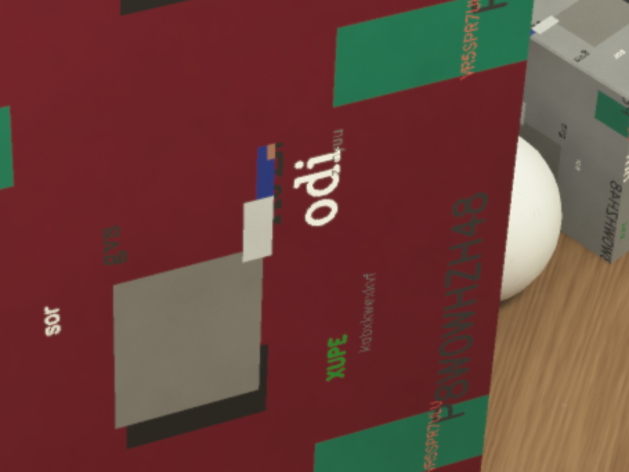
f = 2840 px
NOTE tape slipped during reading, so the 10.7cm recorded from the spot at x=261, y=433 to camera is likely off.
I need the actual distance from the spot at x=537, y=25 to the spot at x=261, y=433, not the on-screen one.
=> 20.5cm
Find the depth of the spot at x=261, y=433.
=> 91.4cm
